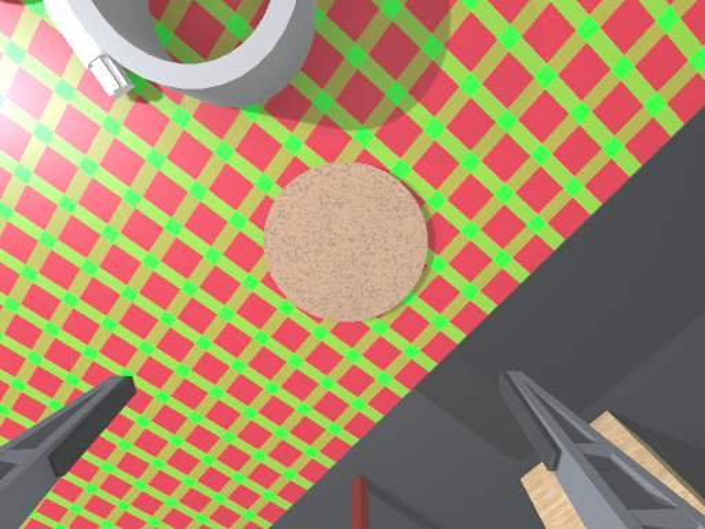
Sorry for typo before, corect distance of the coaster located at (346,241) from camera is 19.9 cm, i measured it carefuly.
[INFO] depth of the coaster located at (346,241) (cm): 19.9
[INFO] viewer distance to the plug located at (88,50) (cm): 16.2
